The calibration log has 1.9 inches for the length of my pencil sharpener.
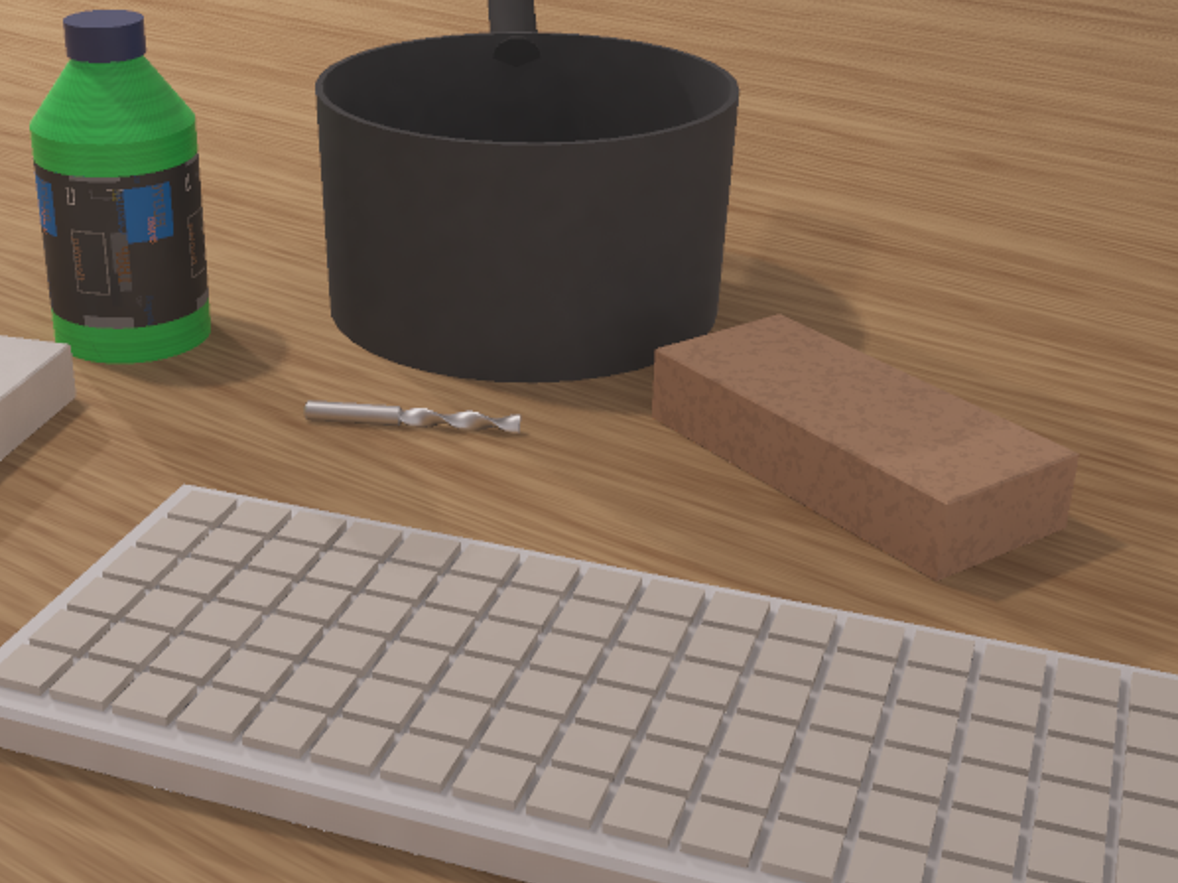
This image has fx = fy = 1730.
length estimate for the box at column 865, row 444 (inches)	5.9
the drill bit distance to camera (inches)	24.8
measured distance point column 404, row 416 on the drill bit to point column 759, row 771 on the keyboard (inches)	9.6
